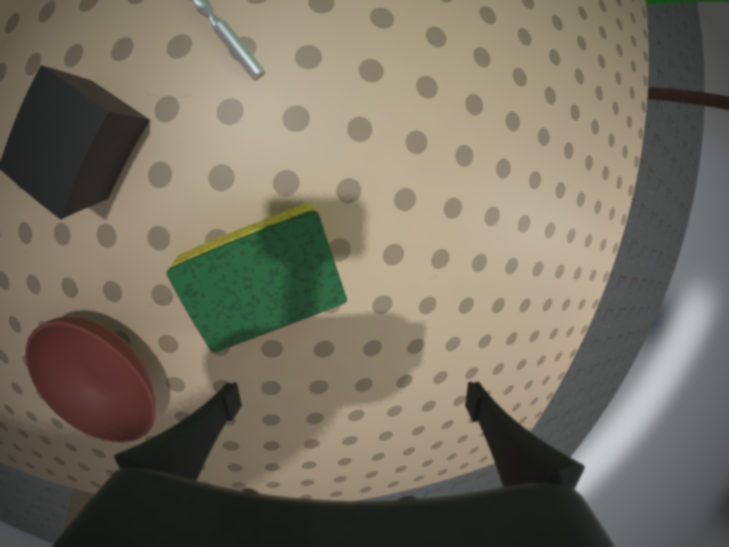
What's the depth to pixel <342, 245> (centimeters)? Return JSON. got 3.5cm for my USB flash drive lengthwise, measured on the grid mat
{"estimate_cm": 23.5}

